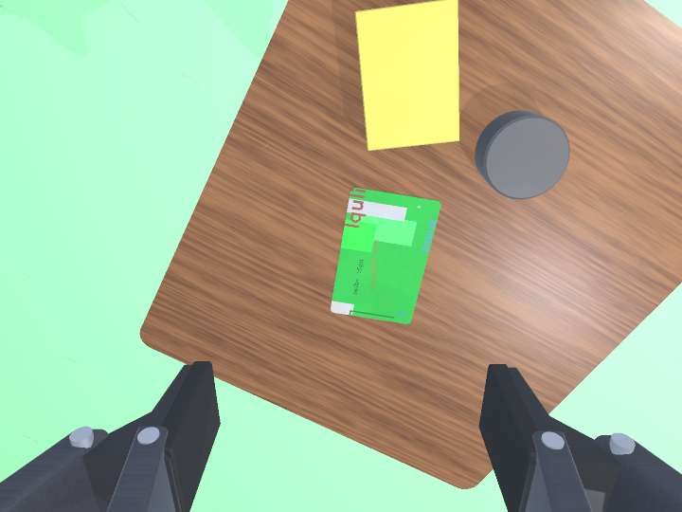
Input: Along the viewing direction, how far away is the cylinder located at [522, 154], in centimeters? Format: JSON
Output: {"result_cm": 23.3}
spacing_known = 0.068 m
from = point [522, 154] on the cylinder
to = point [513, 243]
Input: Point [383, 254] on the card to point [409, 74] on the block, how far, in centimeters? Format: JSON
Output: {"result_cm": 11.5}
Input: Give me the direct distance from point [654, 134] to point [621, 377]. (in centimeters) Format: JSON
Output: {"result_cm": 17.7}
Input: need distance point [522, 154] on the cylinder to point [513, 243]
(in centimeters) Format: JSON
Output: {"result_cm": 6.8}
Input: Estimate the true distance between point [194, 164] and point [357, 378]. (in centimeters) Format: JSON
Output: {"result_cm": 19.2}
